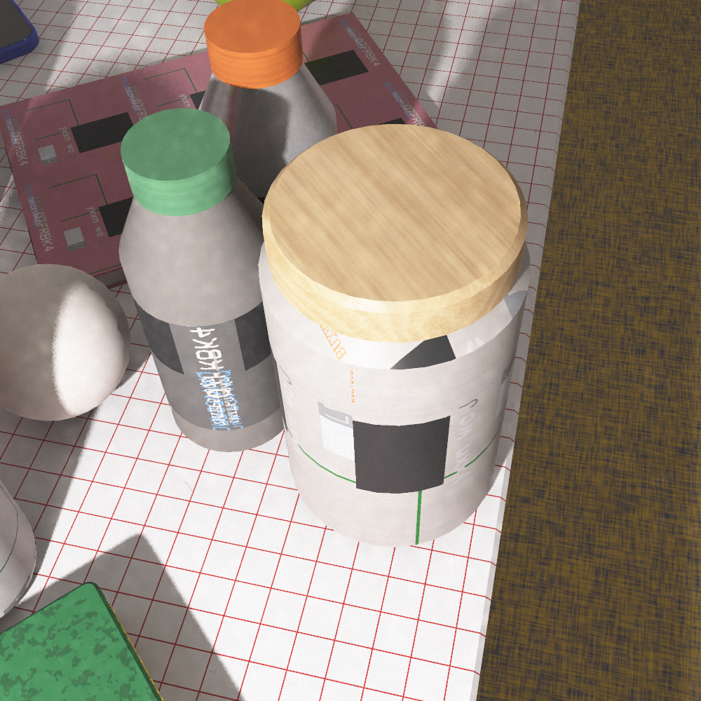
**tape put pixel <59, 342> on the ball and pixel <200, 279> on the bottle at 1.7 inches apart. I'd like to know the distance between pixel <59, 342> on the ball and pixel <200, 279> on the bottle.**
1.7 inches

